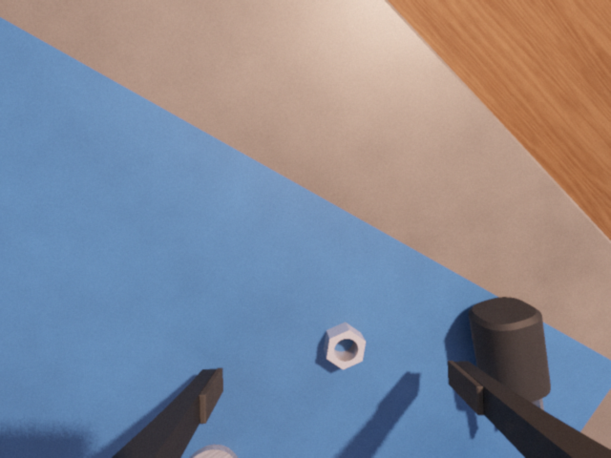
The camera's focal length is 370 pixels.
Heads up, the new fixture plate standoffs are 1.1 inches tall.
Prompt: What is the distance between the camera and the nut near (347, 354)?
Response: 6.5 inches

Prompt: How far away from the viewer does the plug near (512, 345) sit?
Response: 5.8 inches

